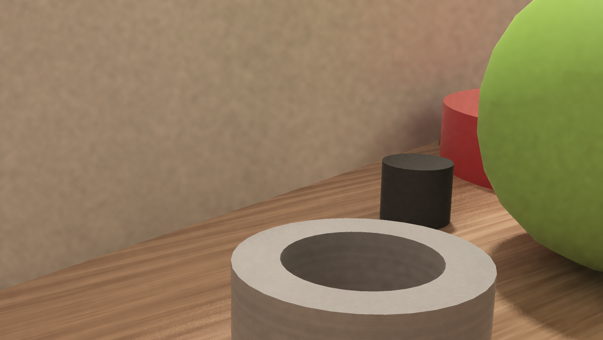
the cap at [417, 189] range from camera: 0.225 m
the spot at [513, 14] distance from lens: 0.394 m
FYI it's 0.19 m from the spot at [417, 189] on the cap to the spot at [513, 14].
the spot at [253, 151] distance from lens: 0.231 m
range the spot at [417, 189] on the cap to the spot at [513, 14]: 0.19 m
